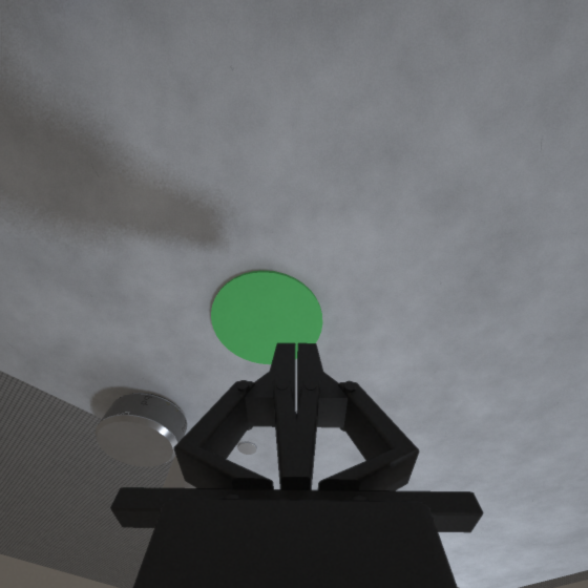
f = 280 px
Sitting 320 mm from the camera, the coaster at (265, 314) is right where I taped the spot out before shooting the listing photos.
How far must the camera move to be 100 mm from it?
220 mm
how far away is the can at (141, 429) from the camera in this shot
364 mm
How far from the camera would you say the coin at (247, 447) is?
449 mm
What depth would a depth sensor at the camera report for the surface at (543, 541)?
587 mm
